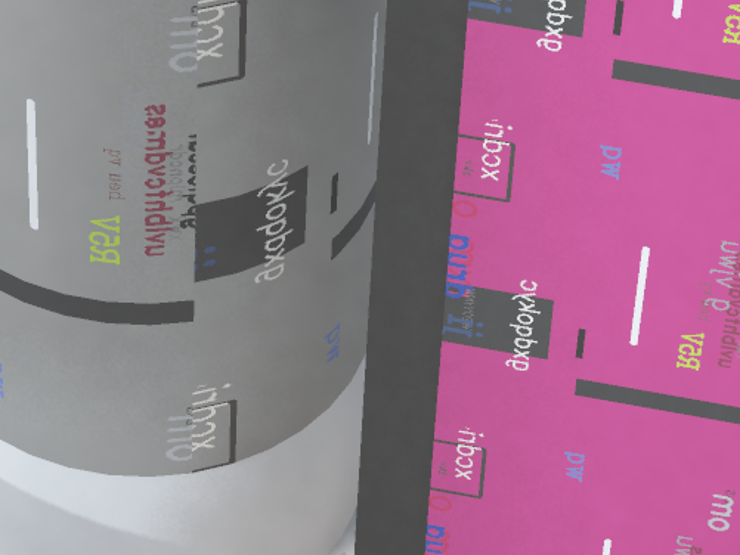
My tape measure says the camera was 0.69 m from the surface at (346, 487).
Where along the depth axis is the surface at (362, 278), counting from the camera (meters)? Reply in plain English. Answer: The surface at (362, 278) is at a depth of 0.654 m.
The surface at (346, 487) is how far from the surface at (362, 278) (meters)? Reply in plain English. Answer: Taking depth into account, the surface at (362, 278) and the surface at (346, 487) are 0.051 m apart.
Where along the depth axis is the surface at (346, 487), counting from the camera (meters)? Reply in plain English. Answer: Seen from the camera, the surface at (346, 487) lies at a depth of 0.69 m.
